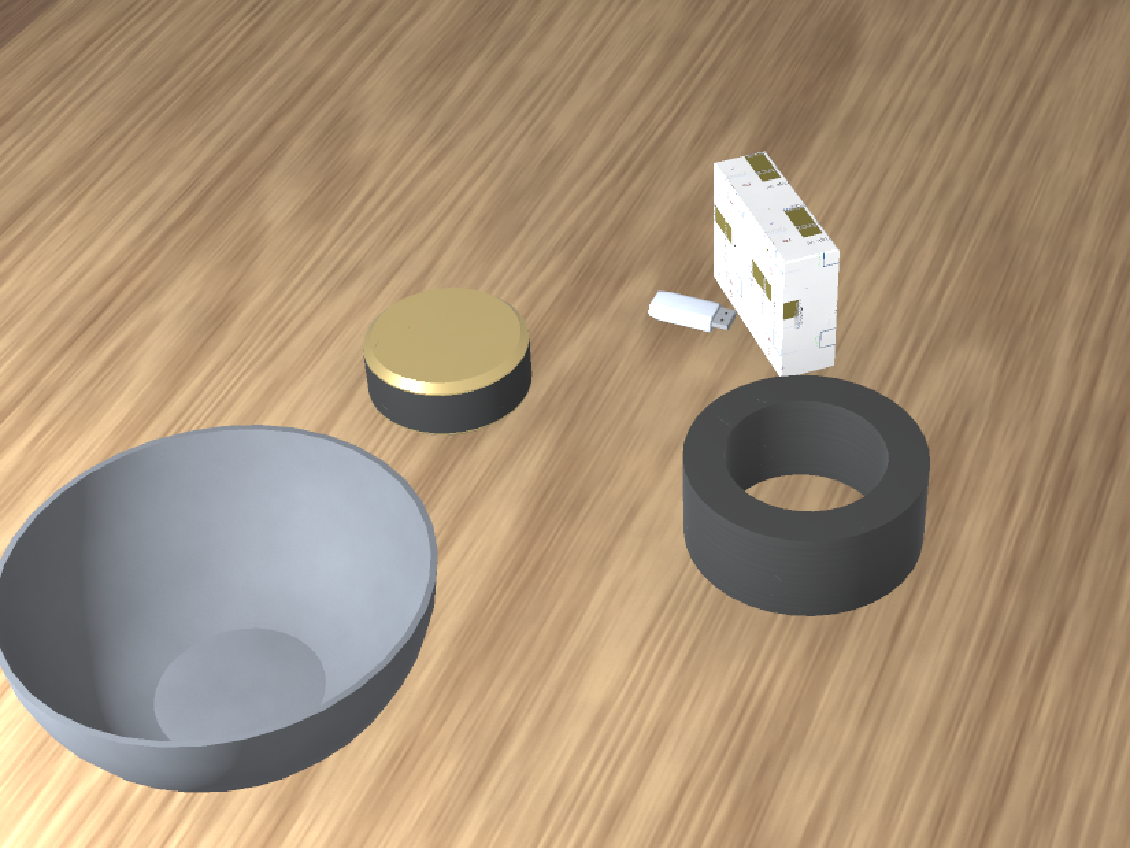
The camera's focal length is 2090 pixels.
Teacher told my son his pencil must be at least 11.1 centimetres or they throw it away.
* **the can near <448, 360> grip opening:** 8.3 centimetres
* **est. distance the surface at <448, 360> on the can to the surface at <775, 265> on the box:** 17.1 centimetres
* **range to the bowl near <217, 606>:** 96.2 centimetres
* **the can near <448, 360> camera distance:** 105.1 centimetres
